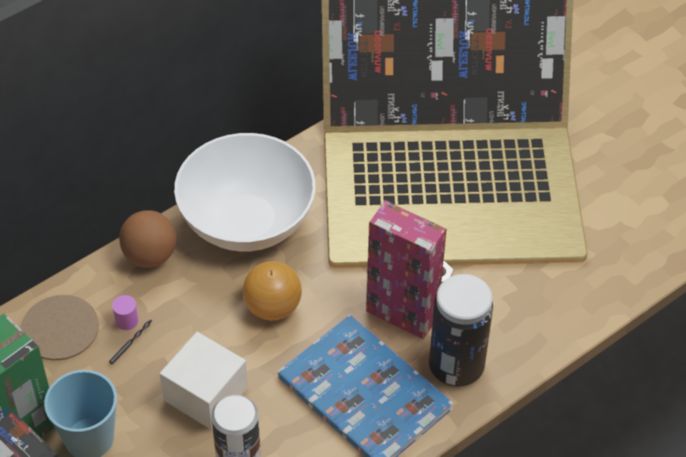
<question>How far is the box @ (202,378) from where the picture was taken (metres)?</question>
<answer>The camera is separated from the box @ (202,378) by 1.89 m.</answer>
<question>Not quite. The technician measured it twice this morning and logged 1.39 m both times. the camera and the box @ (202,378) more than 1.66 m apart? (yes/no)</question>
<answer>no</answer>
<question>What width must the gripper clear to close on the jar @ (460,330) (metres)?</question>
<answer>The width across the jar @ (460,330) works out to 0.05 m.</answer>
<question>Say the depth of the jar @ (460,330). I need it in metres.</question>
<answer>In camera coordinates, the jar @ (460,330) has a depth of 1.36 m.</answer>
